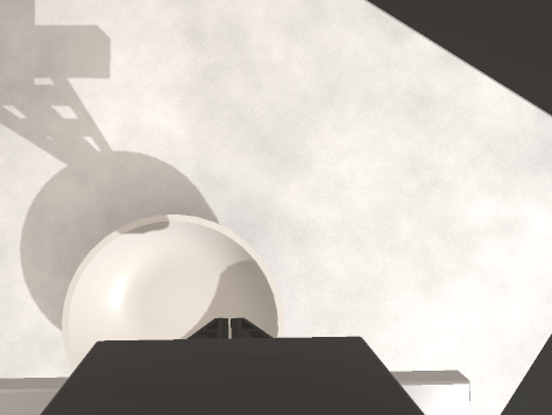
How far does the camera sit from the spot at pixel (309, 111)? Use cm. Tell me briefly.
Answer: Seen from the camera, the spot at pixel (309, 111) lies at a depth of 20.1 cm.
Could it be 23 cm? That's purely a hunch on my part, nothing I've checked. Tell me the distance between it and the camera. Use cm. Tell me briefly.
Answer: Seen from the camera, the spot at pixel (309, 111) lies at a depth of 20.1 cm.
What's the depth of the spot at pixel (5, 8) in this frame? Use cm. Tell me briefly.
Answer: The camera sees the spot at pixel (5, 8) at a depth of 17.7 cm.
